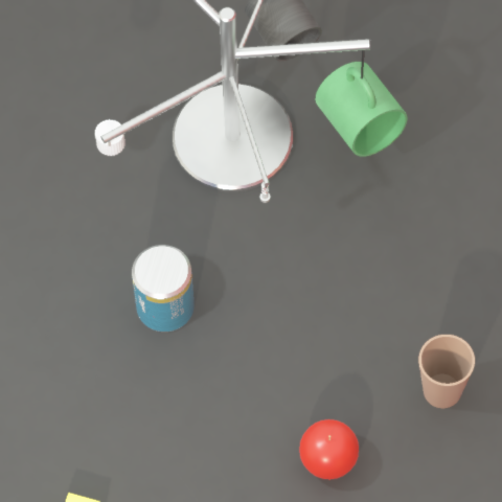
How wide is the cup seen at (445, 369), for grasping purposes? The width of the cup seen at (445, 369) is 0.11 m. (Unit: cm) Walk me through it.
Actual span = 11.0 cm, as given
There's nothing to calculate: the width is 11.0 cm.
